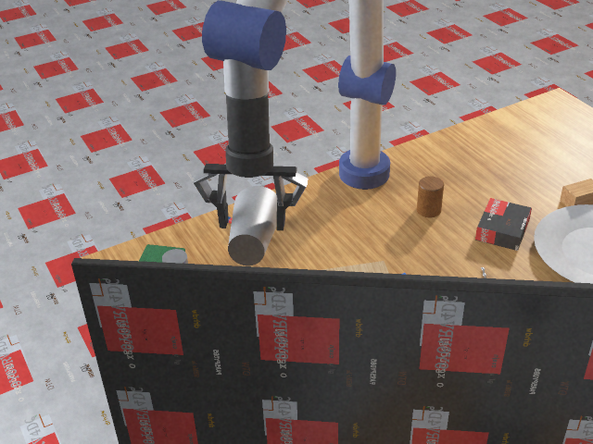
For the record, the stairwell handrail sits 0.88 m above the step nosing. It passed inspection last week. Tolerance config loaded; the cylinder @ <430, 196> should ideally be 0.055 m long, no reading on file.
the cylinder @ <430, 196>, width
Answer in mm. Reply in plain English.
Approximately 40 millimeters.
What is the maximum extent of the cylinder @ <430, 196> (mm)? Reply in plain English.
Probably 67 millimeters.
